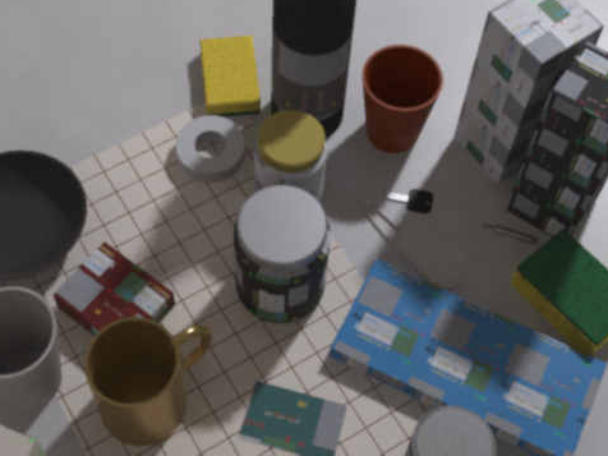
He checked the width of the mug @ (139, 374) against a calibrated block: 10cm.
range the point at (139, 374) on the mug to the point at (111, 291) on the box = 9cm
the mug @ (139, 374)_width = 10cm
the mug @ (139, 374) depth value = 116cm
